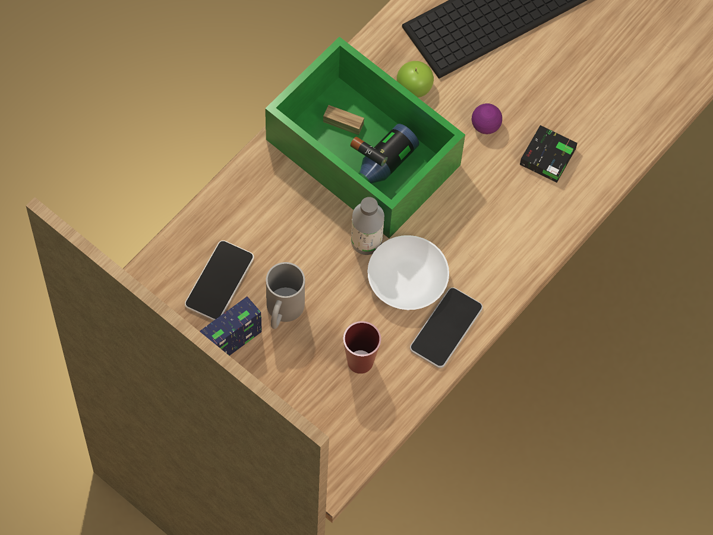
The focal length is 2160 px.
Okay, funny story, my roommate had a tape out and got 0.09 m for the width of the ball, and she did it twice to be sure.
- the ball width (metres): 0.09
